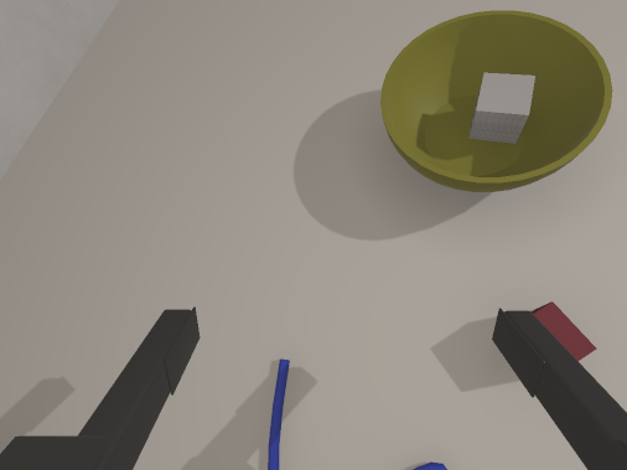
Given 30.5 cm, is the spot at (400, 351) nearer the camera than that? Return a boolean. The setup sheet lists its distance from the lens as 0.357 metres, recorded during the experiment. false
